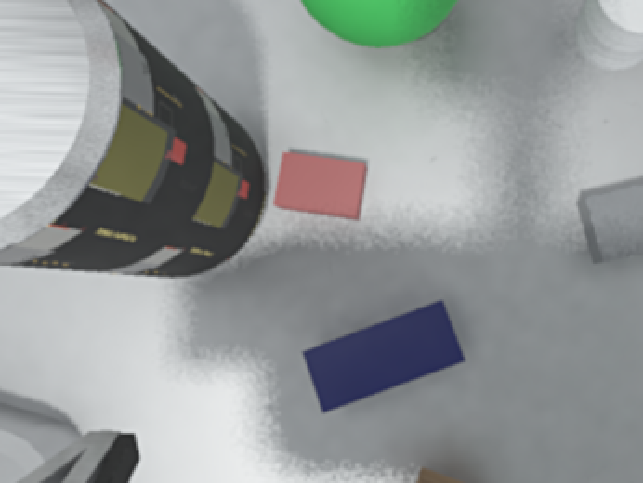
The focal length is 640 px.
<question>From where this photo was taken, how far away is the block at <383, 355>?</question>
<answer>About 0.214 m</answer>
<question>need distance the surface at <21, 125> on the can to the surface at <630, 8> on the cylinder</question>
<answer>About 0.178 m</answer>
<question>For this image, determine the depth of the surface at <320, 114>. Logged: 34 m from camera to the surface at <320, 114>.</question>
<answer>It looks closer to 0.244 m, so I'd double-check that 34 m.</answer>
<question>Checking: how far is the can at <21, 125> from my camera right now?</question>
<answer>About 0.127 m</answer>
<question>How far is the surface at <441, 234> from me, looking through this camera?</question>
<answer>About 0.232 m</answer>
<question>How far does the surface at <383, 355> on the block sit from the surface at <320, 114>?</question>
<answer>About 0.094 m</answer>
